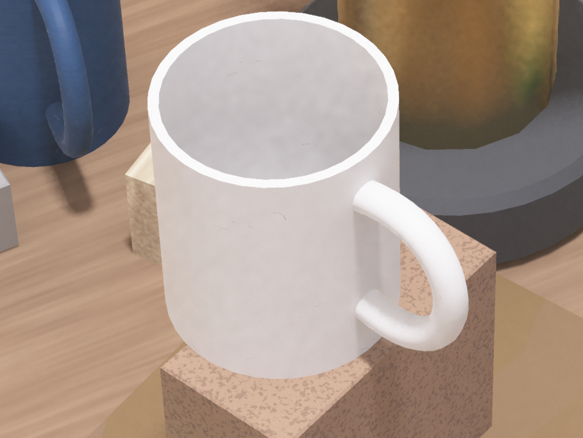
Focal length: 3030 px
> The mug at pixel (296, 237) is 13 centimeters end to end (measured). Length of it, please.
13 centimeters.
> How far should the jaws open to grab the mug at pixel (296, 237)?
~8.7 centimeters.
